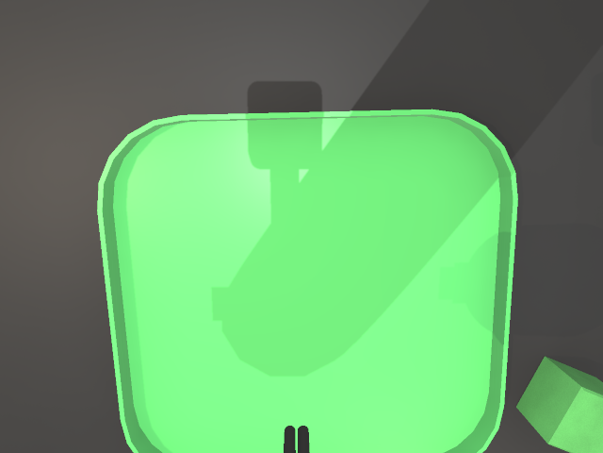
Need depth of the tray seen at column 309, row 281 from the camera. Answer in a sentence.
That's 29.8cm.
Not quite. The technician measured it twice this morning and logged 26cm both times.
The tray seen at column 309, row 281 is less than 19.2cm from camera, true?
no
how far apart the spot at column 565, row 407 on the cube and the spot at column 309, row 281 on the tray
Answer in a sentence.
I get 15.8cm.
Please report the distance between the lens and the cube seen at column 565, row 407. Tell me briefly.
24.4cm from the camera.
